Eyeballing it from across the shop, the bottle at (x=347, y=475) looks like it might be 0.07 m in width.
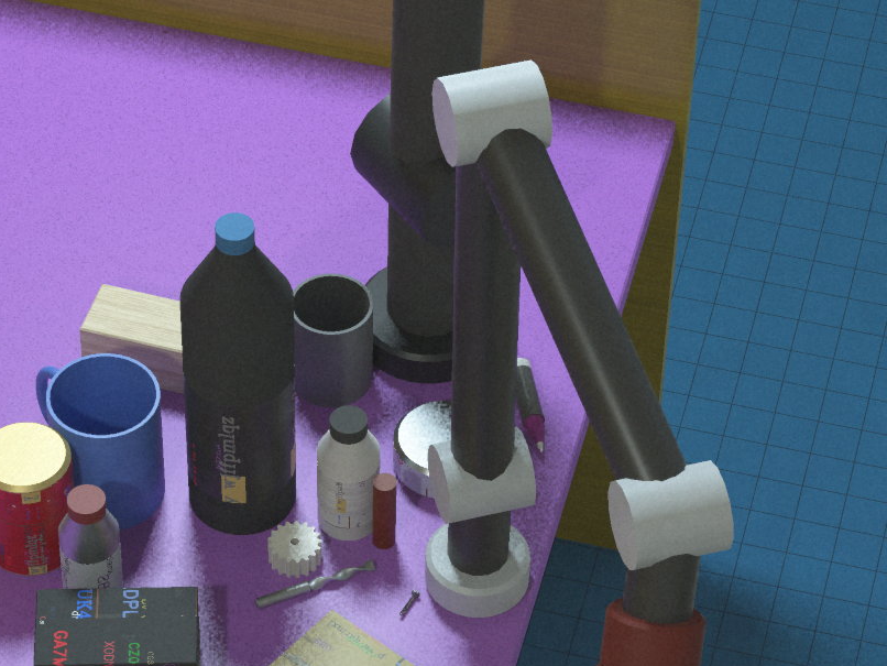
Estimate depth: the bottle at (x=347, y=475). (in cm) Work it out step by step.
Real size ≈ 4.9 cm
Edge pixels: (317, 472), (379, 472)
Size in pixels = 379 − 317 = 62 px
Focal length ≈ 3590 px
Distance = focal length × real size / size in pixels = 3590 × 4.9 / 62 = 283.7 cm
